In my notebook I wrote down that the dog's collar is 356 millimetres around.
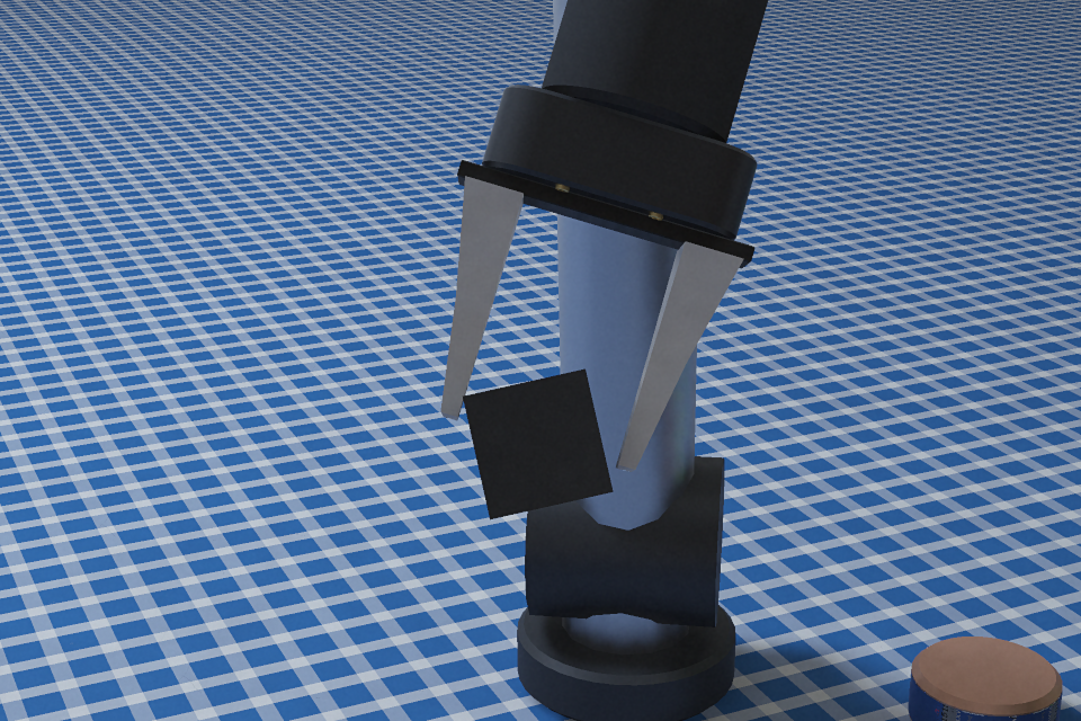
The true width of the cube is 42 millimetres.
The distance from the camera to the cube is 619 millimetres.
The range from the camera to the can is 1025 millimetres.
